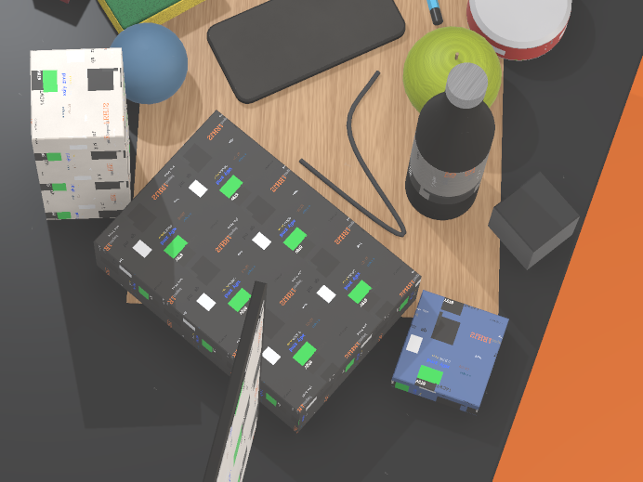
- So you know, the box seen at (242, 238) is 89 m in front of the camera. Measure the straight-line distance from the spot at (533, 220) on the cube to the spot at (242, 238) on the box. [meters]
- 0.23 m
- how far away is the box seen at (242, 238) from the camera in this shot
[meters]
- Roughly 2.05 m. The 89 m figure must have the wrong number or unit.
